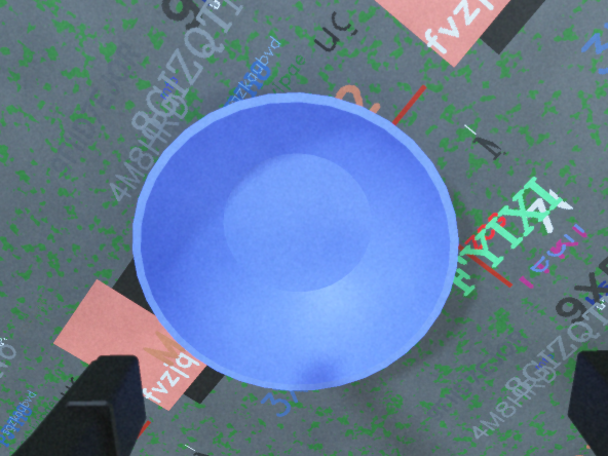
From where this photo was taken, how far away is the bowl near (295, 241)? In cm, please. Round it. 23 centimeters
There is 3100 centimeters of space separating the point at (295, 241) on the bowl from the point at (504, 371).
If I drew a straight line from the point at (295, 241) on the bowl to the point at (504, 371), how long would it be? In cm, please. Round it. I think there's been a mix-up: it looks like 12 centimeters, not 3100 centimeters.
